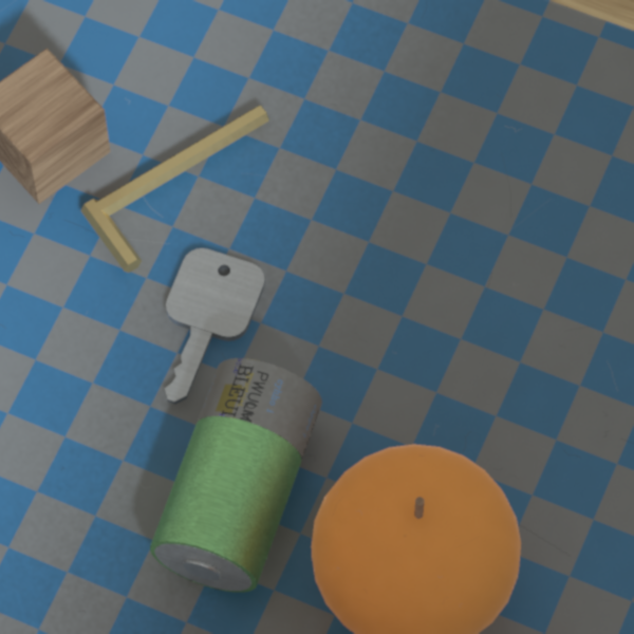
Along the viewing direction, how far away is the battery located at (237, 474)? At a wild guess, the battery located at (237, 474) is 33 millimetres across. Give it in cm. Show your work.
Physical size ≈ 3.2 cm
Opposite edges: (185, 455), (289, 494)
Apparent size = √((289 − 185)² + (494 − 455)²) = 111 px
Focal length ≈ 2820 px
Distance = focal length × physical size ÷ apparent size = 2820 × 3.2 ÷ 111 = 81.3 cm
